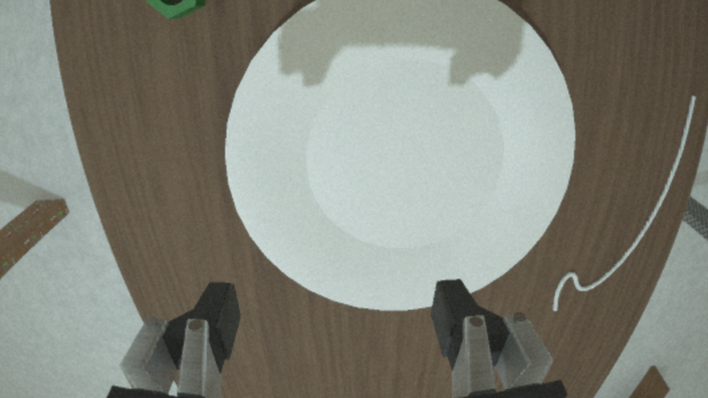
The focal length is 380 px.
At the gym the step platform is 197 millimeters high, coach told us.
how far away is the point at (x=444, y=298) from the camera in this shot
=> About 121 millimeters.
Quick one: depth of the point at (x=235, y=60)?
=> About 213 millimeters.
